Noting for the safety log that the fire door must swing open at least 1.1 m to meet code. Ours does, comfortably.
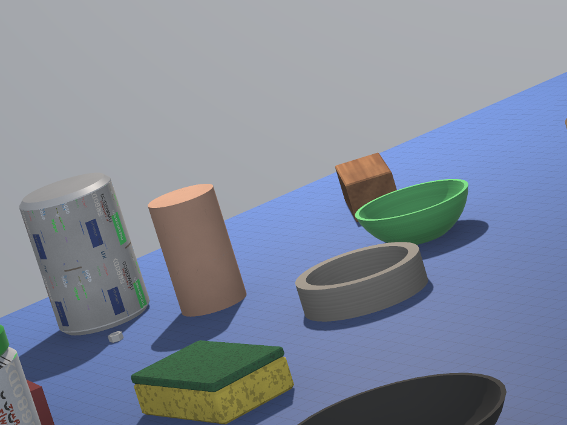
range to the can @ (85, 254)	1.8 m.
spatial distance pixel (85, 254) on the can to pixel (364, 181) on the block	0.25 m.
